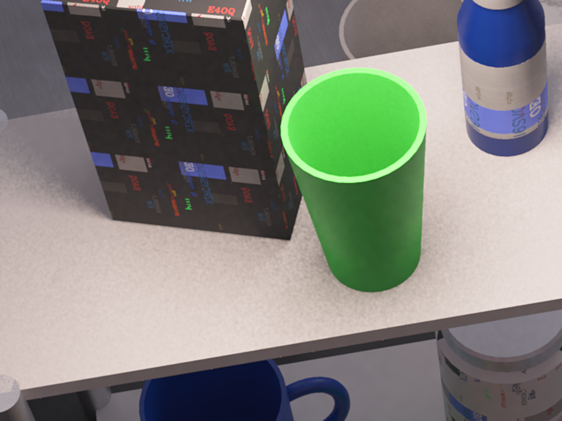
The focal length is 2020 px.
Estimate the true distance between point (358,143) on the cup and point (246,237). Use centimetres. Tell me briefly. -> ~8.5 cm
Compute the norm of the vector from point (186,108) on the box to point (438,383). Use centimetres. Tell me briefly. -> Around 41.1 cm.
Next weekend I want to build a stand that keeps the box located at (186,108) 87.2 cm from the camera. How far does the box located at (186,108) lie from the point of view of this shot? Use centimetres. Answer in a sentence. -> That's 94.8 cm.
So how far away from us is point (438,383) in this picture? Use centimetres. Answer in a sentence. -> It's about 129.7 cm away.
